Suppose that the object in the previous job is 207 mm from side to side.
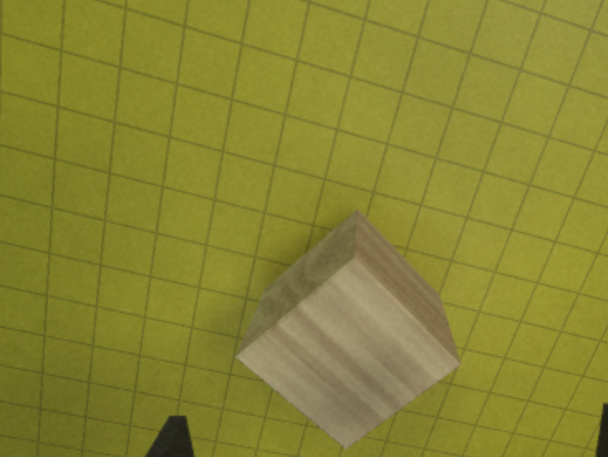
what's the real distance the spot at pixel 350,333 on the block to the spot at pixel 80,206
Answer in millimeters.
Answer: 140 mm
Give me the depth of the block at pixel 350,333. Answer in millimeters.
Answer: 181 mm
